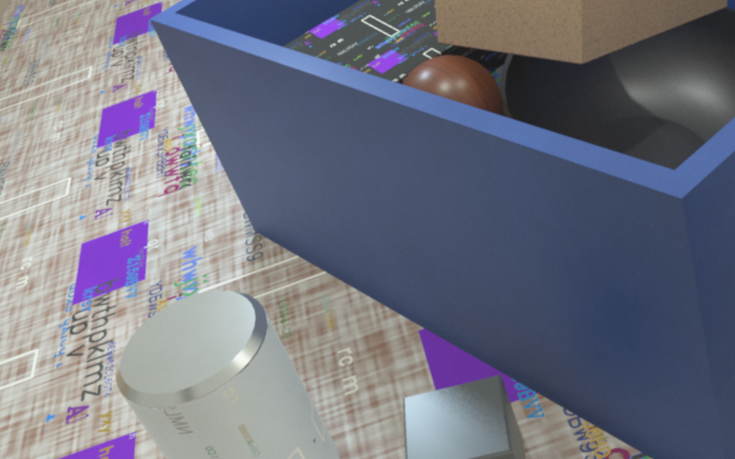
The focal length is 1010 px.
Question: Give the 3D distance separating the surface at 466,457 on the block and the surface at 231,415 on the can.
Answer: Approximately 10.5 cm.

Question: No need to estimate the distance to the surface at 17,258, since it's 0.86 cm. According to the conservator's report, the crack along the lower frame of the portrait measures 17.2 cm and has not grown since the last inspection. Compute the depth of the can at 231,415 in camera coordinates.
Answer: Approximately 44.7 cm.

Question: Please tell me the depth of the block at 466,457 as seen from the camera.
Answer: Approximately 43.7 cm.

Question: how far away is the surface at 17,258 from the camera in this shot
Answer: I think there's been a mix-up: it looks like 80.8 cm, not 0.86 cm.

